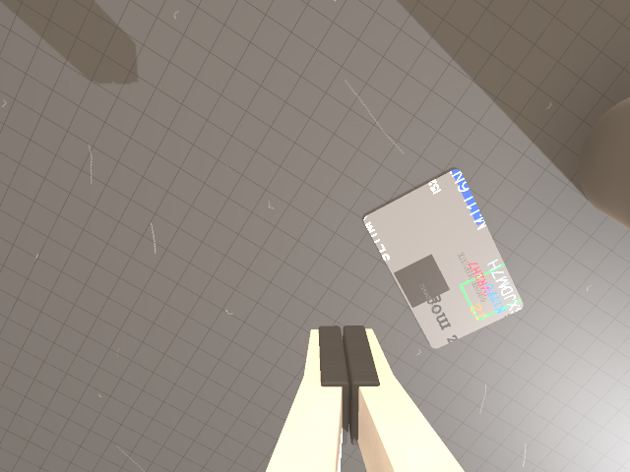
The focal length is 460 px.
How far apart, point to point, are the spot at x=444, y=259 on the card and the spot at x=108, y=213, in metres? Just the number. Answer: 0.176
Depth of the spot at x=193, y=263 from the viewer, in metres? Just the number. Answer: 0.244
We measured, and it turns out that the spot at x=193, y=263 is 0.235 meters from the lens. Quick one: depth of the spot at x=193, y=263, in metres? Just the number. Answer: 0.235
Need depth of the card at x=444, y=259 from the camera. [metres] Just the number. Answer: 0.231
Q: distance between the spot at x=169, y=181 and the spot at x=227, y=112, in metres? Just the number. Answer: 0.044
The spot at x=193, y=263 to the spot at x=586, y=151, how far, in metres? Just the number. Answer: 0.195
